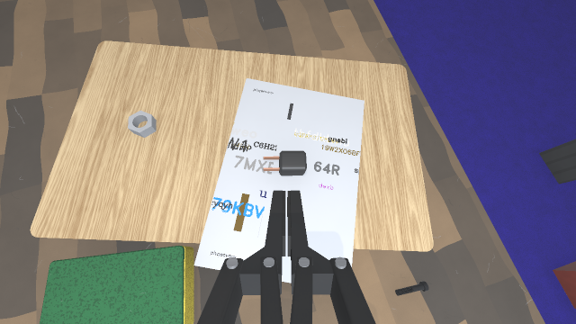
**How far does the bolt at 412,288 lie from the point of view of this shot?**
approx. 10.4 inches

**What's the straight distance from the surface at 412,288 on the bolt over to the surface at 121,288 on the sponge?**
approx. 10.8 inches

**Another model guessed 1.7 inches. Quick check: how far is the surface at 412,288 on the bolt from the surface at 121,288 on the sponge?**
approx. 10.8 inches

